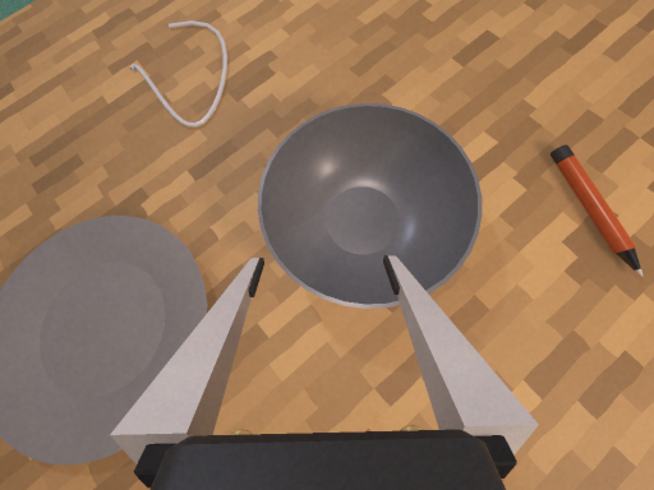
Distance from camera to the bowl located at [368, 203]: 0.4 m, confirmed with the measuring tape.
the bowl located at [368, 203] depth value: 0.4 m
